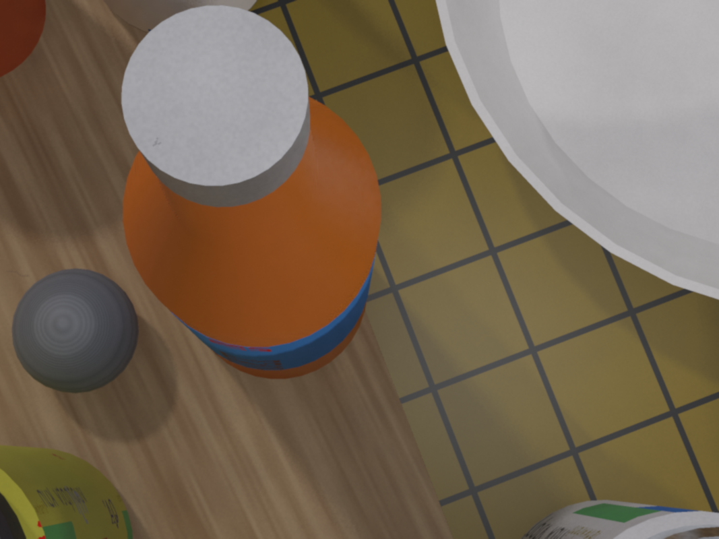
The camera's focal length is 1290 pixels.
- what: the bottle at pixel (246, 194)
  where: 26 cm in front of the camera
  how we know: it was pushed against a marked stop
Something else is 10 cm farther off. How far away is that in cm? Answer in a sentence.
That would be 36 cm.
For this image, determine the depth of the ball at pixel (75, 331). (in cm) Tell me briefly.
47.6 cm from the camera.
